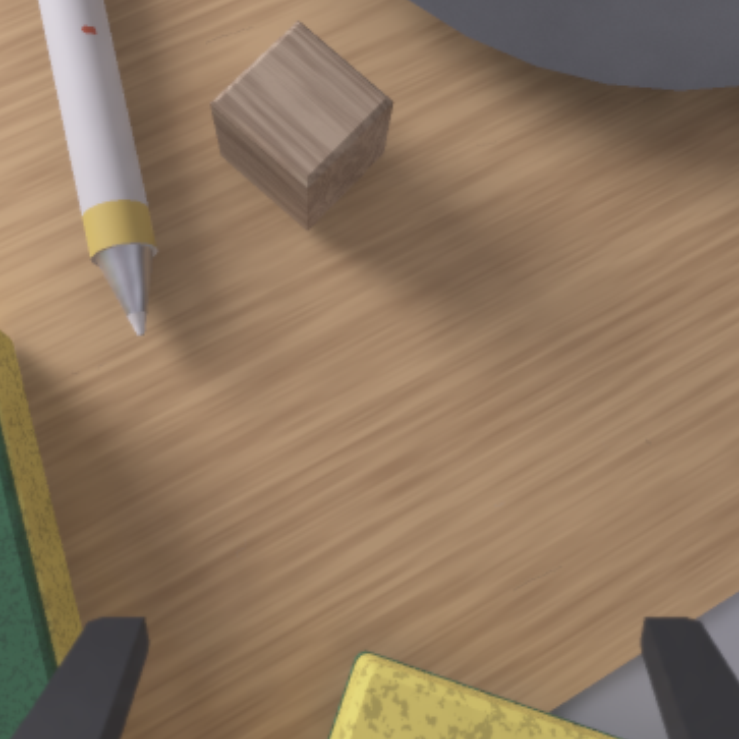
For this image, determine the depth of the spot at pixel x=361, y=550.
About 0.211 m
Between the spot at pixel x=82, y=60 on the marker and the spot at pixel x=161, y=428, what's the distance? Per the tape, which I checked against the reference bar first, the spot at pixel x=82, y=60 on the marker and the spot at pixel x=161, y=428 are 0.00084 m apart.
0.00084 m can't be right. It looks like about 0.09 m.
